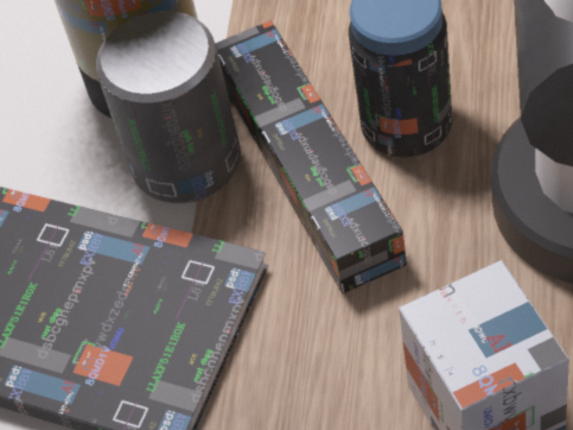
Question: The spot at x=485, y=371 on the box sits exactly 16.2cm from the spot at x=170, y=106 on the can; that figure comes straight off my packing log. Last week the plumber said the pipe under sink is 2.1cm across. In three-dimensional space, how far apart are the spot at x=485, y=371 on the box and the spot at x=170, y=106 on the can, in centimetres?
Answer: 16.2

